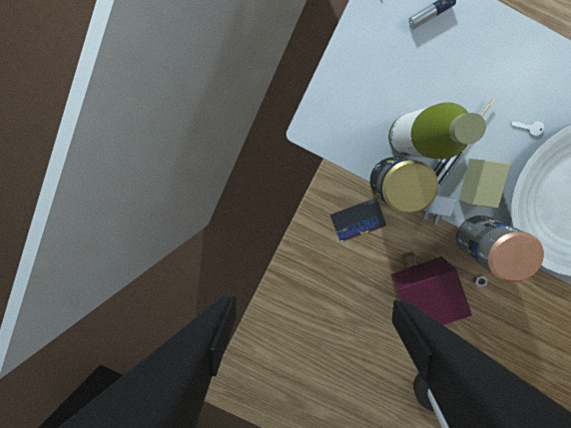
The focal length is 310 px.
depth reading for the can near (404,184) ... 41.1 cm
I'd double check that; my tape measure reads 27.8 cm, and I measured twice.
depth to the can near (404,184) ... 27.8 cm
